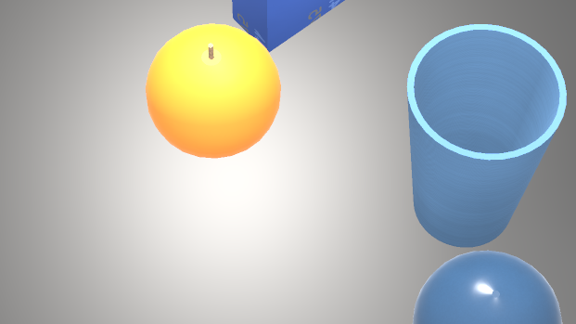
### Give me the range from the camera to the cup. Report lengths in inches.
29.8 inches

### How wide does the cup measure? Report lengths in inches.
2.5 inches

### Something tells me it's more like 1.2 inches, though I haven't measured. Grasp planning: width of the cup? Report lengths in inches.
2.5 inches

